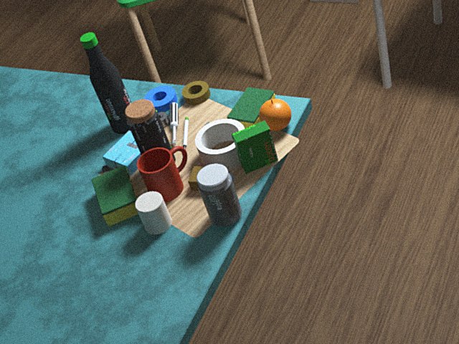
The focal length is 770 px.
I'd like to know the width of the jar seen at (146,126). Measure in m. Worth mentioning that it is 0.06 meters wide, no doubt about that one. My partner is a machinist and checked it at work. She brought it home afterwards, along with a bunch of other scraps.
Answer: 0.06 meters
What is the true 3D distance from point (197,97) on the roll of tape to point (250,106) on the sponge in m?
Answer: 0.14 meters
